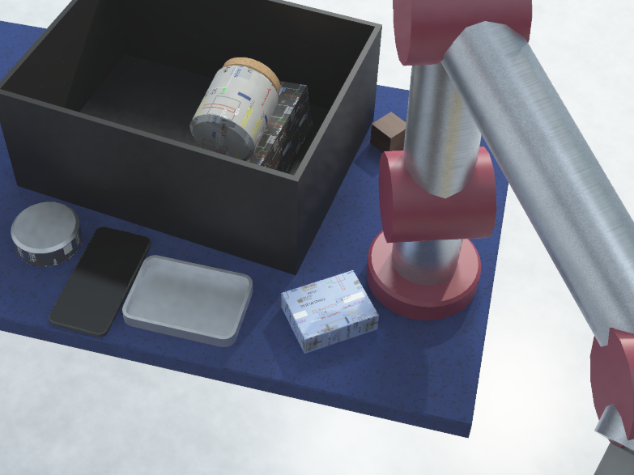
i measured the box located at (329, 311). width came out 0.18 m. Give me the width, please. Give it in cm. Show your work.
Actual size ≈ 18.0 cm (your figure)
There's nothing to calculate: the width is 18.0 cm.
